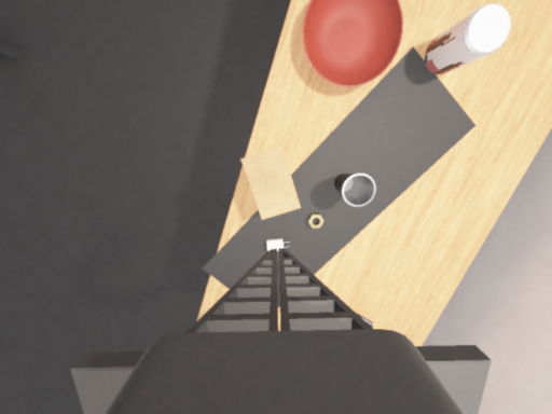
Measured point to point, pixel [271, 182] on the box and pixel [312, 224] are 17 centimetres apart.
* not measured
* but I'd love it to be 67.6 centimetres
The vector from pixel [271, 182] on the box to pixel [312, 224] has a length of 17 centimetres.
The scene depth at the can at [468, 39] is 37.5 centimetres.
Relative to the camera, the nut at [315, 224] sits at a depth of 55.4 centimetres.
